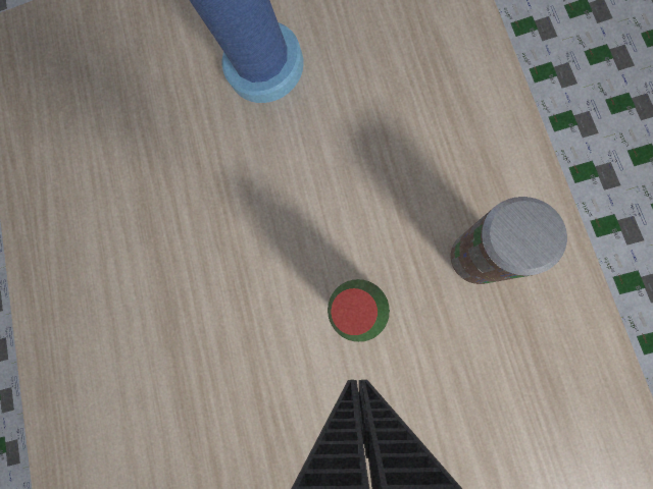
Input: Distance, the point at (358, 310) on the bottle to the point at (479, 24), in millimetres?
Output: 355
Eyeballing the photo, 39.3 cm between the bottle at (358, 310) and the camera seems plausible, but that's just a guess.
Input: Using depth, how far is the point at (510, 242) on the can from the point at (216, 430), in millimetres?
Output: 332
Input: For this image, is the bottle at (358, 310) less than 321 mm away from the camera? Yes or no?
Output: yes
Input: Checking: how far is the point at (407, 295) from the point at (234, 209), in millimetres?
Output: 207
